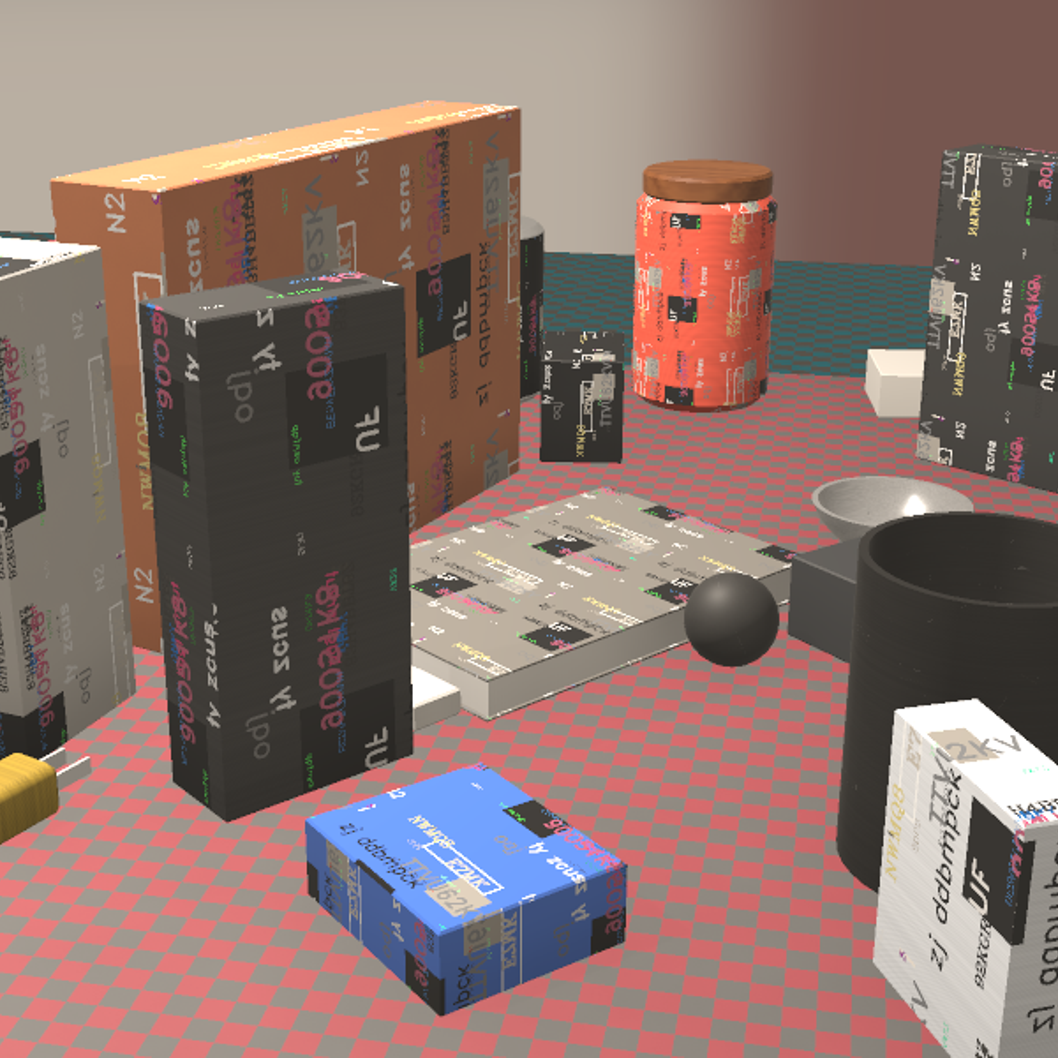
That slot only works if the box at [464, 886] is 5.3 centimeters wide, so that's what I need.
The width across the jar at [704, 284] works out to 8.2 centimeters.
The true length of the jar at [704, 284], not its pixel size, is 15.2 centimeters.
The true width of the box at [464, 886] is 7.9 centimeters.
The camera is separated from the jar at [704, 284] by 105.6 centimeters.
